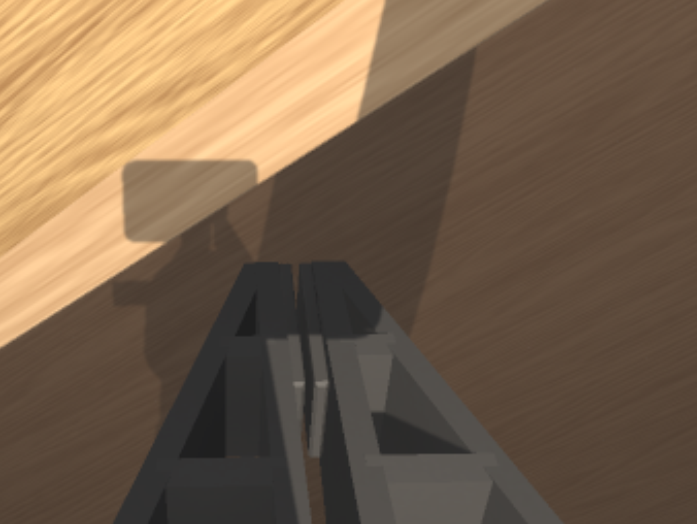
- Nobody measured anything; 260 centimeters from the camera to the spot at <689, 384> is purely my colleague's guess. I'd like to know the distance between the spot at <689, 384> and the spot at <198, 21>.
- 181 centimeters
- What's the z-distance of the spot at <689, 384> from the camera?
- 197.1 centimeters
